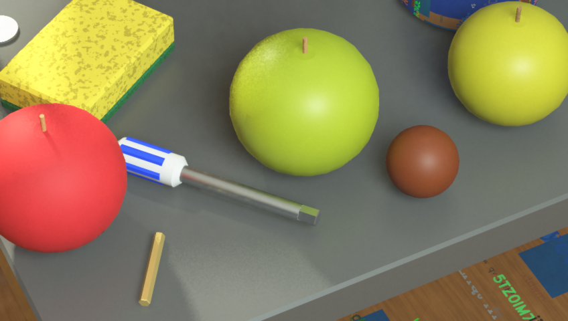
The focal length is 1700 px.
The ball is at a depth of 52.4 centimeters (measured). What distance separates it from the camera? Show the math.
Distance from the camera = 52.4 cm (as stated)
So the depth is 52.4 cm.
